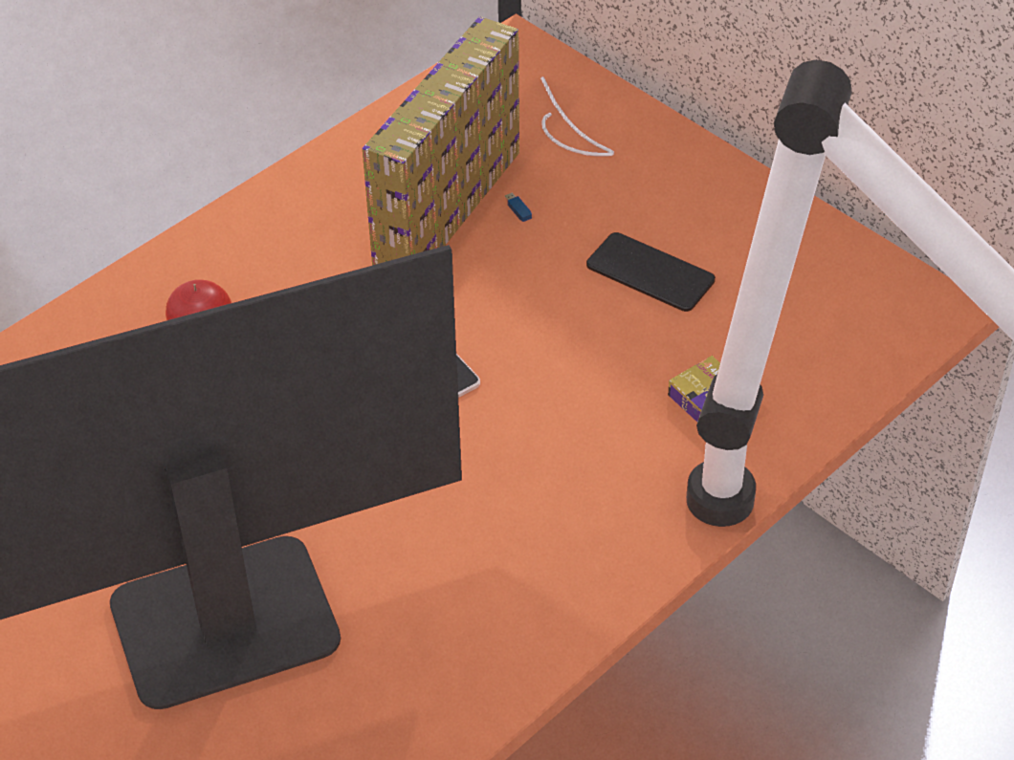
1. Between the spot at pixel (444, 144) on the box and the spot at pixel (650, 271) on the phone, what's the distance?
0.3 meters
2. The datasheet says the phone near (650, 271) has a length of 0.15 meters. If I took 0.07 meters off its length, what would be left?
0.08 meters
